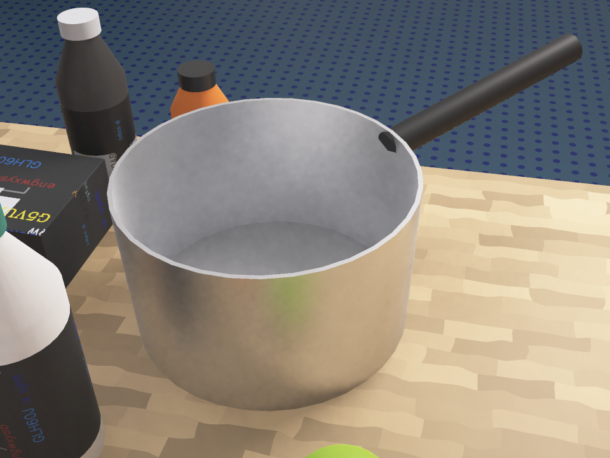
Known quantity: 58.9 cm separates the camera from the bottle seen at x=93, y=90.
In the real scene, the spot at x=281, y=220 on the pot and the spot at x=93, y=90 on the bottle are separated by 17.9 cm, point to point.
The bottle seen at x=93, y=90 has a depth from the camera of 58.9 cm.
